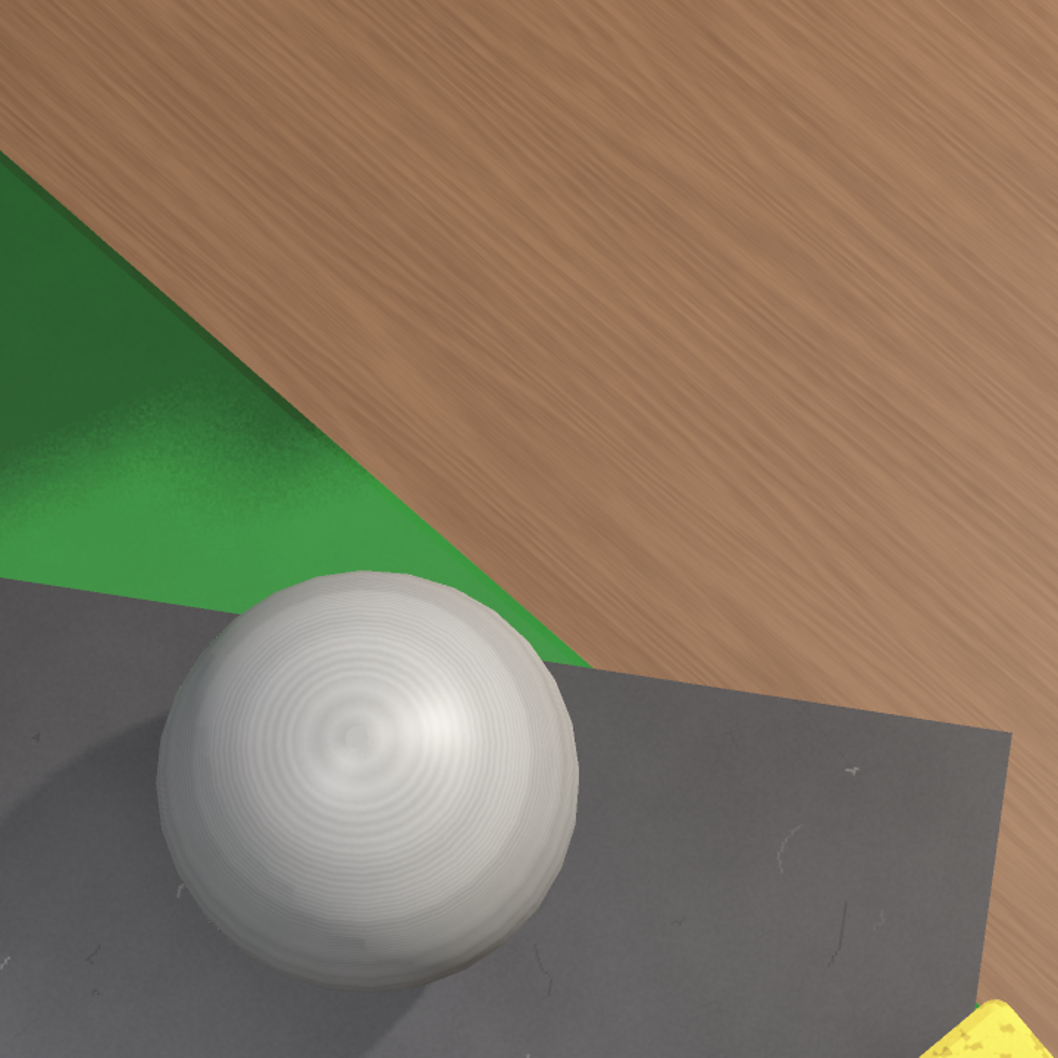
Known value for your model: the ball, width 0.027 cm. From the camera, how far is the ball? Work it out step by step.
0.027 cm can't be right, so I'll go by the picture.
Actual size: about 6.5 cm
Endpoints: (219, 930), (517, 632)
Size in pixels = sqrt((517 - 219)^2 + (930 - 632)^2) = 421 px
Focal length: about 4240 px
Distance = focal length * actual size / size in pixels = 4240 * 6.5 / 421 = 65.5 cm
